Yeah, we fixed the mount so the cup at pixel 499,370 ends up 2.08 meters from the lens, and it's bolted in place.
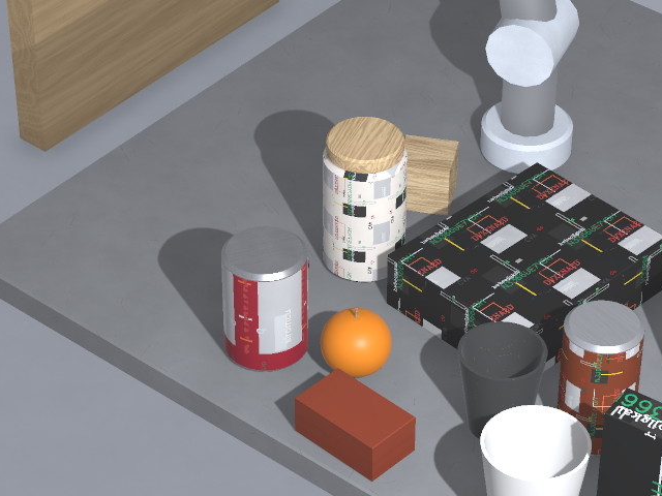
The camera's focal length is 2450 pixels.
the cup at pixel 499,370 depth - 2.08 meters
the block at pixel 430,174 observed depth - 2.28 meters
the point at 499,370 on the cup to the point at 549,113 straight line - 0.35 meters
